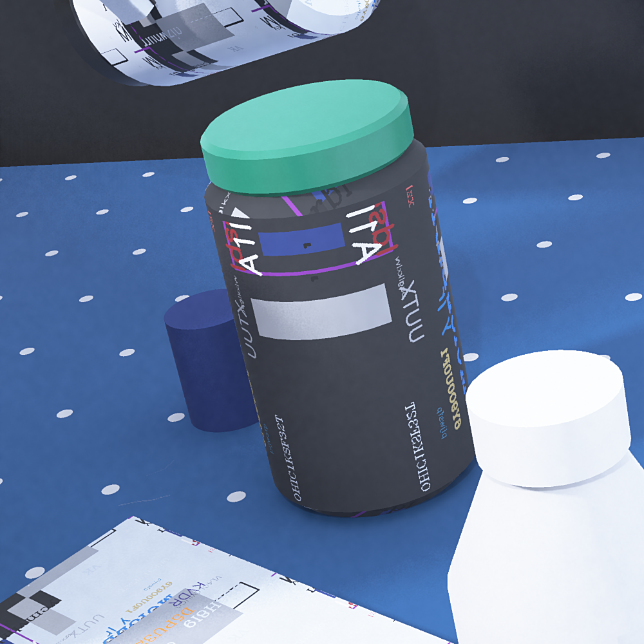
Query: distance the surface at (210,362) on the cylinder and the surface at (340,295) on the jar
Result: 0.115 m
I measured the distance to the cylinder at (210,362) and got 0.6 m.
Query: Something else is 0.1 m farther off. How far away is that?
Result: 0.7 m
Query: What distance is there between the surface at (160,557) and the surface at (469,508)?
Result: 0.101 m
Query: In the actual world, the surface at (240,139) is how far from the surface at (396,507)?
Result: 0.131 m
